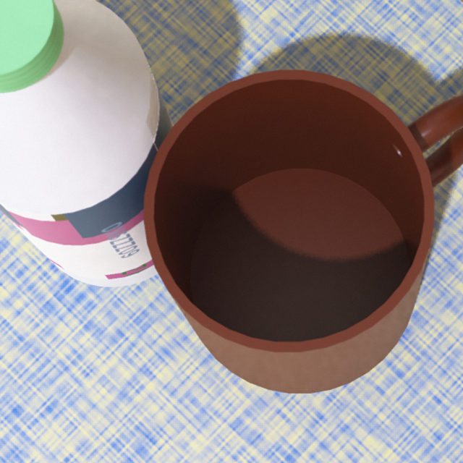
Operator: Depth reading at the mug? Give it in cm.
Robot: 52.4 cm
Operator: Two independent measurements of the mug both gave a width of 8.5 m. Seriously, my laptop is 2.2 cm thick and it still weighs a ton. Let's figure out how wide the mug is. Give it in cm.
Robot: It looks closer to 8.5 cm, so I'd double-check that 8.5 m.
